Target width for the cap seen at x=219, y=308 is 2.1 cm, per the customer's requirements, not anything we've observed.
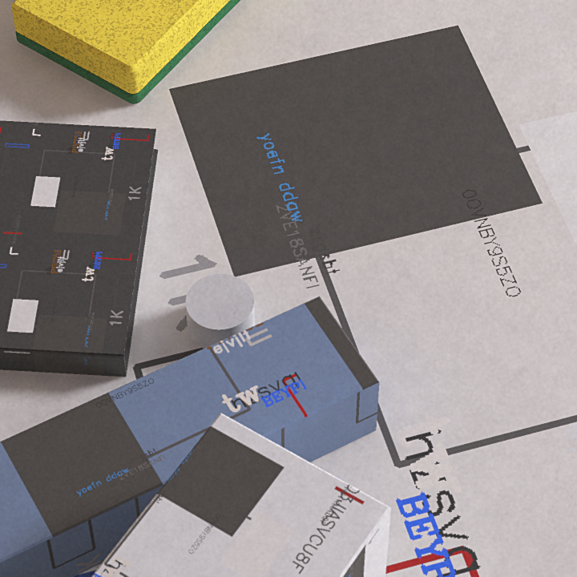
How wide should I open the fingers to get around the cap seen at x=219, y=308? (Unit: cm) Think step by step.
Distance: about 80.1 cm
Edges: (186, 320), (250, 291)
Apparent size = sqrt((250 - 186)^2 + (320 - 291)^2) = 70 px
Focal length: about 1950 px
Real size = distance * apparent size / focal length = 80.1 * 70 / 1950 = 2.9 cm
